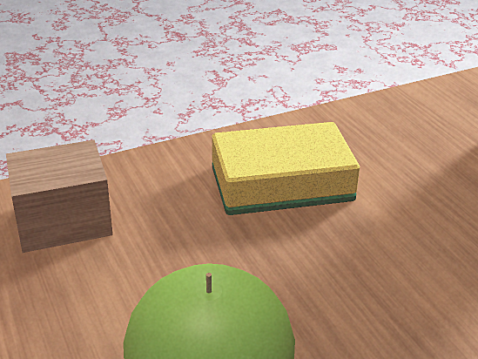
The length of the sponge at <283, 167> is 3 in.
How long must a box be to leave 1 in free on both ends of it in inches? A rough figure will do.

5

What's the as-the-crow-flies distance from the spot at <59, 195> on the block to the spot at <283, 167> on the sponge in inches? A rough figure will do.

4

